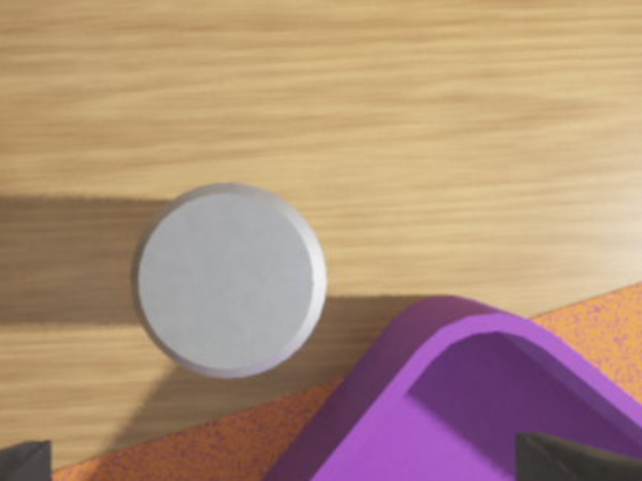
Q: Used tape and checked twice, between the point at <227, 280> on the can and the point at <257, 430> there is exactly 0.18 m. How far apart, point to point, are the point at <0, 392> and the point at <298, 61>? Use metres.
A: 0.291
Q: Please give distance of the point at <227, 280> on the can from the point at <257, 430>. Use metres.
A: 0.18
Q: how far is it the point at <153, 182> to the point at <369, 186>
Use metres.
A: 0.14
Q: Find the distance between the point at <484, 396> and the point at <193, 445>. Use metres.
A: 0.191
